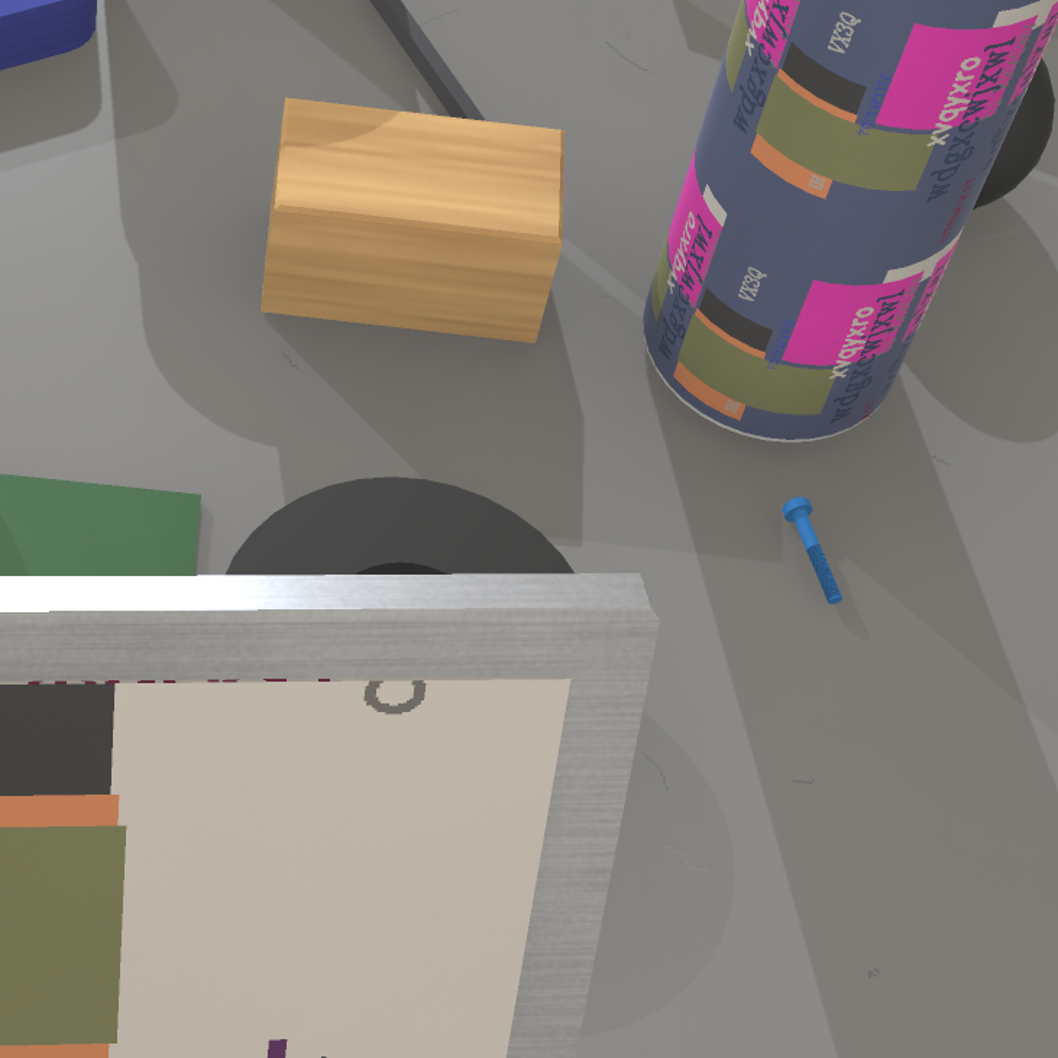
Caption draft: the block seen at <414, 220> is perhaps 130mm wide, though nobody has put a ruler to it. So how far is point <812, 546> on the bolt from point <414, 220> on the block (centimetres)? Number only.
10.1
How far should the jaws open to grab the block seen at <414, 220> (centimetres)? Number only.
5.8
